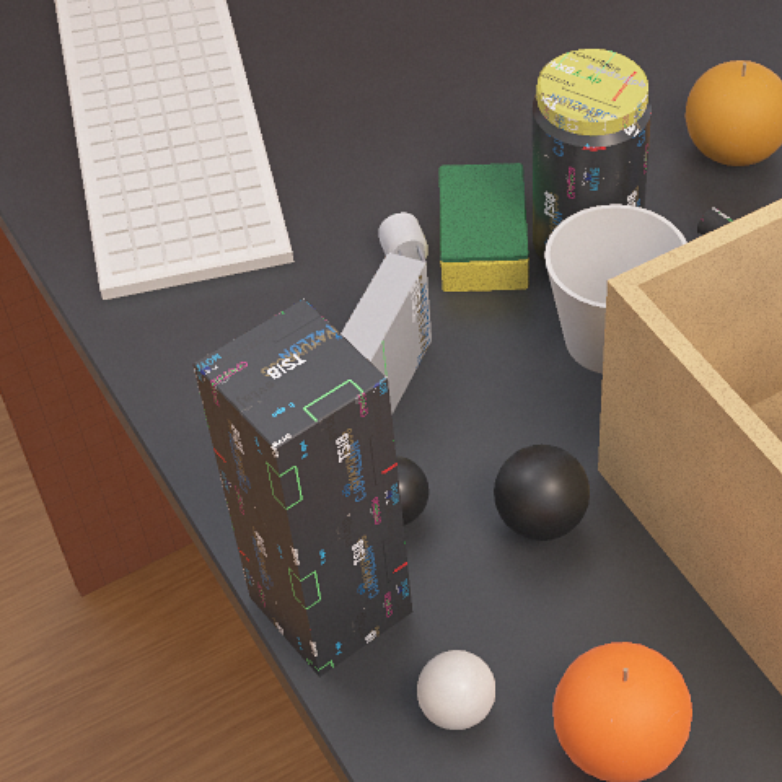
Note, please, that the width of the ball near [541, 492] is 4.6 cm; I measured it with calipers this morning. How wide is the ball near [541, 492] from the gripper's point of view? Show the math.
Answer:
Real size ~ 4.6 cm (your figure)
So the width is 4.6 cm.
